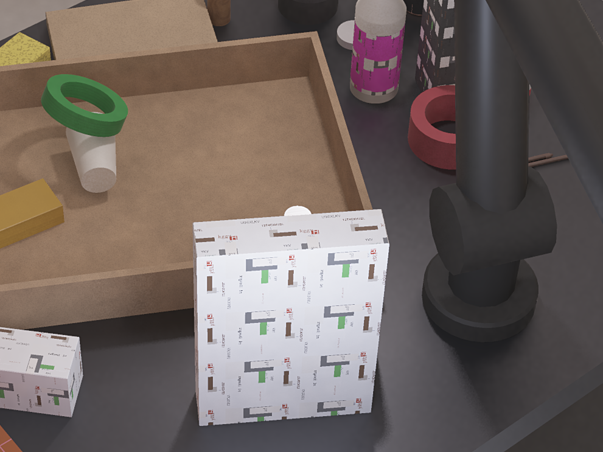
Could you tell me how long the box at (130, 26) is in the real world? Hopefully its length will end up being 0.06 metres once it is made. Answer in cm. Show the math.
Distance from the camera ≈ 239.9 cm
Edges: (48, 34), (209, 16)
Size in the image = √((209 - 48)² + (34 - 16)²) = 162 px
Focal length ≈ 1680 px
Physical size = distance from the camera · size in the image / focal length = 239.9 · 162 / 1680 = 23.1 cm
